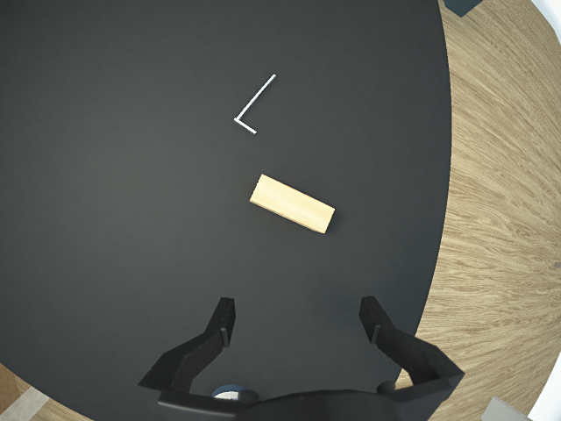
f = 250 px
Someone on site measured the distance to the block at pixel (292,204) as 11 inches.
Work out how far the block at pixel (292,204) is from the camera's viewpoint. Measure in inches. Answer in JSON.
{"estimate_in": 11}

